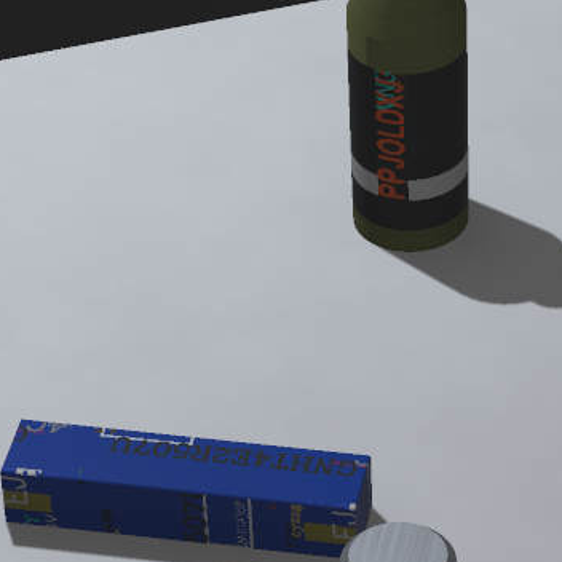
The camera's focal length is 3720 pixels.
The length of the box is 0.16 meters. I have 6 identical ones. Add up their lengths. 0.96 meters
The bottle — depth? 1.71 meters
